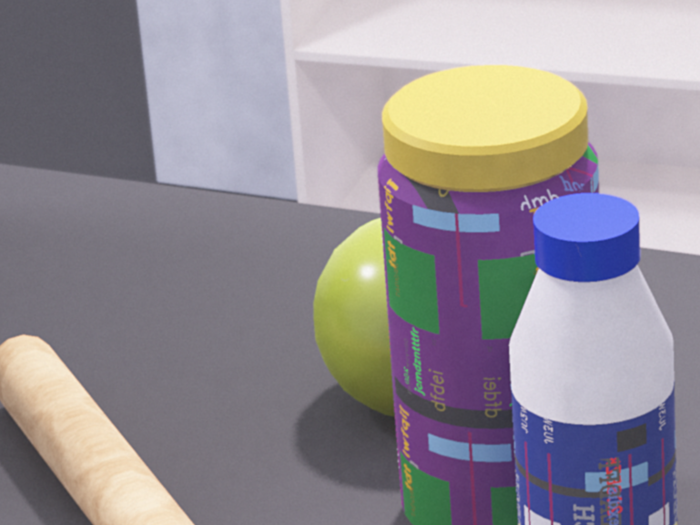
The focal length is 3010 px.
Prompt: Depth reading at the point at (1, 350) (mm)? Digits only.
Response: 1039

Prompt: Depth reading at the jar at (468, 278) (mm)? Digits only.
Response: 894

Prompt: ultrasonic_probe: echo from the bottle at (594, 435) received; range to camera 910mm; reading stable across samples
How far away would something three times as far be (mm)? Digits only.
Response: 2730

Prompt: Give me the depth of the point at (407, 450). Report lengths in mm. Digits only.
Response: 997

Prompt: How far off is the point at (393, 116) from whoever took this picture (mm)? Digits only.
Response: 952

